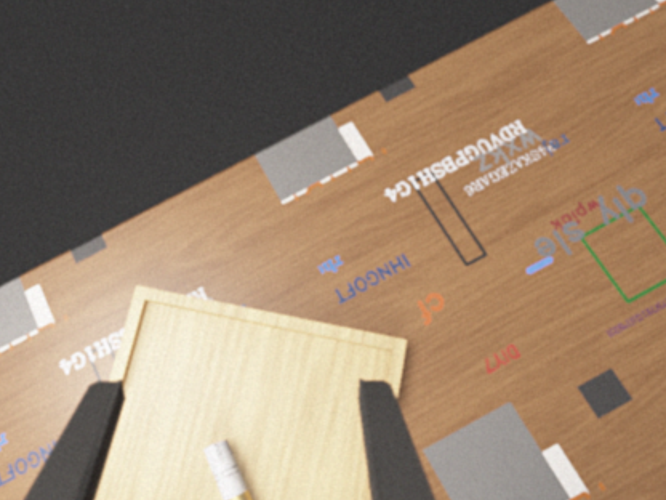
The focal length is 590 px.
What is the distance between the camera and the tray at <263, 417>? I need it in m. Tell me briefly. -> About 0.338 metres from the camera.
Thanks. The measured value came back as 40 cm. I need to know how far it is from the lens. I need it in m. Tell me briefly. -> 0.4 metres, going by the figure you gave.
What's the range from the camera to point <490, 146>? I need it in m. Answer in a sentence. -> That's 0.464 metres.
